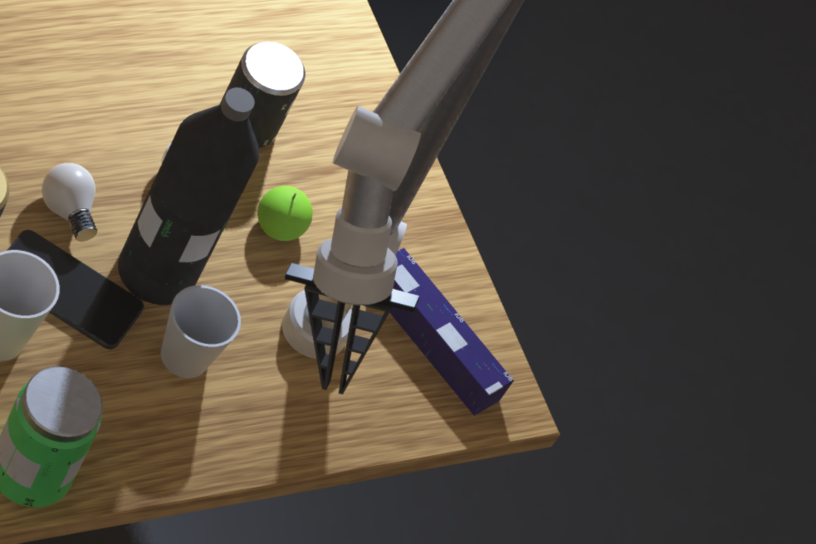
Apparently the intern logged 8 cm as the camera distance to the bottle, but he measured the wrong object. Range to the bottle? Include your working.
Actual size ≈ 8.5 cm
Edges: (156, 176), (231, 213)
Size in pixels = √((231 - 156)² + (213 - 176)²) = 84 px
Focal length ≈ 2720 px
Distance = focal length · actual size / size in pixels = 2720 · 8.5 / 84 = 275.2 cm
